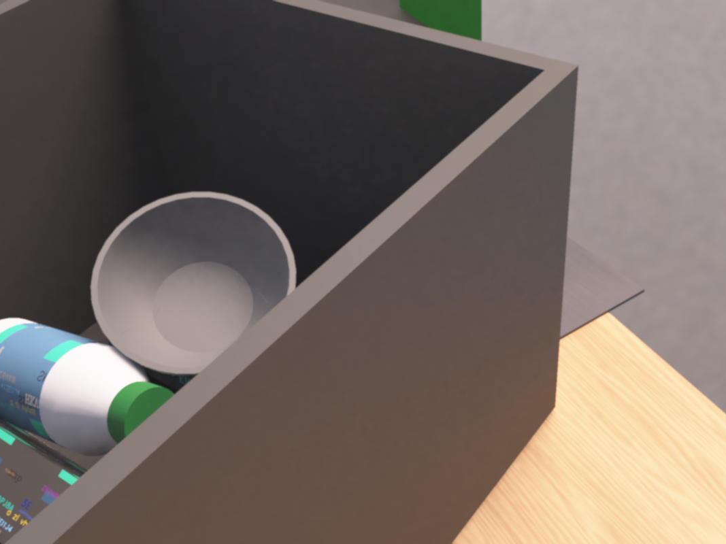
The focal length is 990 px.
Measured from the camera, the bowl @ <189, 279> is 50.7 centimeters away.
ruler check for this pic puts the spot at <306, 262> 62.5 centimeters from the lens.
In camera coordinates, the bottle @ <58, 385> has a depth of 44.4 centimeters.
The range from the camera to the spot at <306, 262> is 62.5 centimeters.
